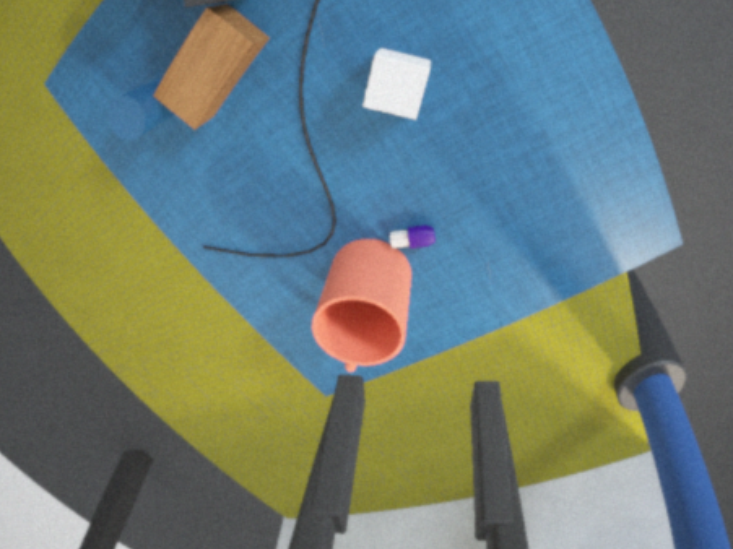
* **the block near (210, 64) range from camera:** 290 mm
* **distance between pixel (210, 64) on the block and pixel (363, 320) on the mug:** 256 mm
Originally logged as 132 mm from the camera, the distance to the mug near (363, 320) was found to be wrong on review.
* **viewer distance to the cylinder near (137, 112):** 298 mm
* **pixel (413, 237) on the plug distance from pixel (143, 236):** 279 mm
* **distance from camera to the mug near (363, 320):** 418 mm
